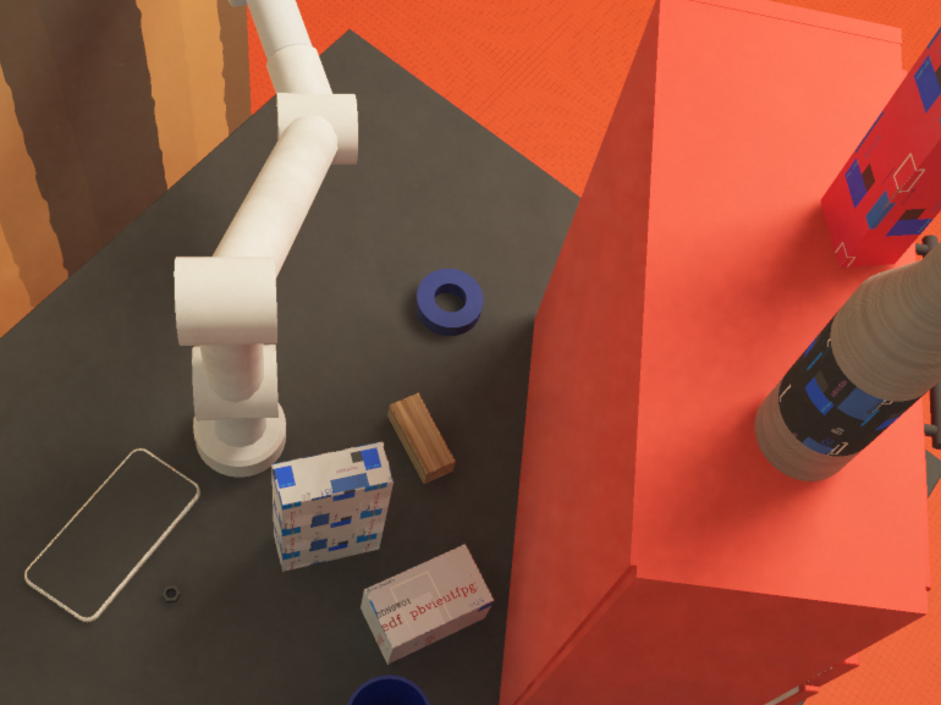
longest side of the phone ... 148 millimetres
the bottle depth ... 596 millimetres
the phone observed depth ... 1105 millimetres
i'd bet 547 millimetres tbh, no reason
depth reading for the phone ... 1105 millimetres
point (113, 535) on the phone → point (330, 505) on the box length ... 234 millimetres
